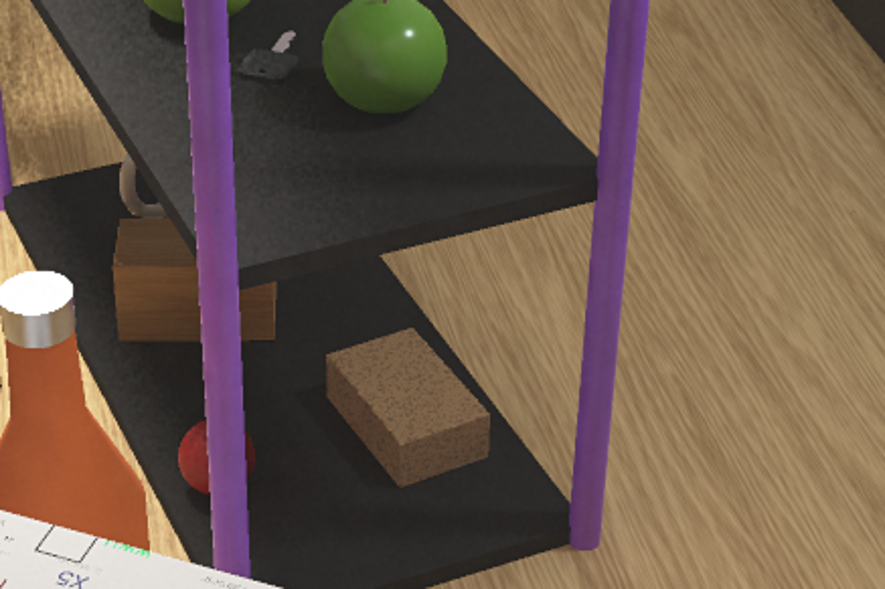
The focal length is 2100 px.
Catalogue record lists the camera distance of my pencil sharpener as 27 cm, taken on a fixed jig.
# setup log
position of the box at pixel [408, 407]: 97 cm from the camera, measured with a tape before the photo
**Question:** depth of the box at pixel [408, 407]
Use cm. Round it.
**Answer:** 97 cm

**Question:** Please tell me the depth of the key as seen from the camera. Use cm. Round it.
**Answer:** approx. 90 cm

